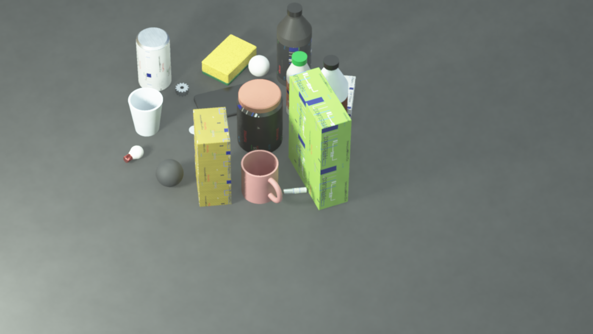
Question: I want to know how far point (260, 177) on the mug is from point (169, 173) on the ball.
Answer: roughly 0.18 metres

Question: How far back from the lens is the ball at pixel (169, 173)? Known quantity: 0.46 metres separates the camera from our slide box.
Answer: Looks like 3.78 metres.

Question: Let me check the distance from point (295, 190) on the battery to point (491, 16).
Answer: It comes to 0.65 metres.

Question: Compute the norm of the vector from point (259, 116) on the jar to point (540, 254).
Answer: Close to 0.59 metres.

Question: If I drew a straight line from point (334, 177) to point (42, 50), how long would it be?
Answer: Around 0.73 metres, point to point.

